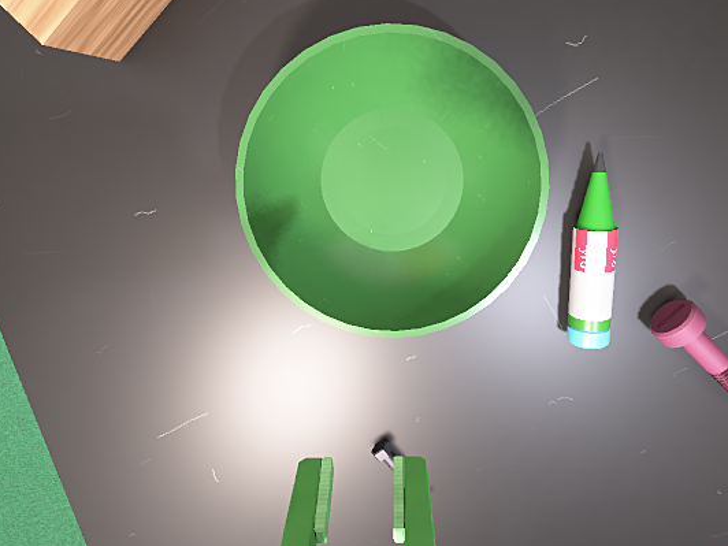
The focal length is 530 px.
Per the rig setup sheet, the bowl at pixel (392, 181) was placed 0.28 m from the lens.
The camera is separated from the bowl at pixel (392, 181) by 0.28 m.
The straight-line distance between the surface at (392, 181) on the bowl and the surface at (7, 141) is 0.208 m.
